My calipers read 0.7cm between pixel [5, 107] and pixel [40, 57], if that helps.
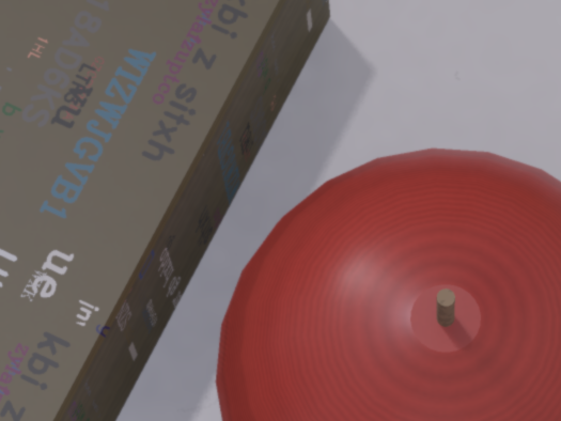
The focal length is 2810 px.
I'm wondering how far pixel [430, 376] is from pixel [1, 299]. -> Approximately 5.2cm
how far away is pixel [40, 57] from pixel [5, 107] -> 0.7cm
